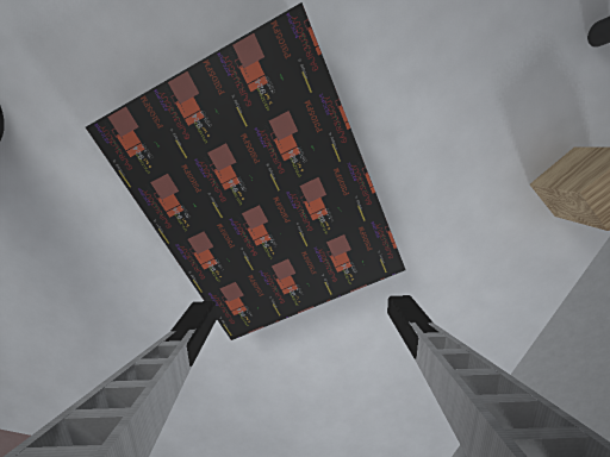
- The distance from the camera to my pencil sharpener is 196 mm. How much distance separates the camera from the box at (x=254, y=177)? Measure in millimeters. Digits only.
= 234
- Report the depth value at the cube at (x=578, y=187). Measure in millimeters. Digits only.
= 235
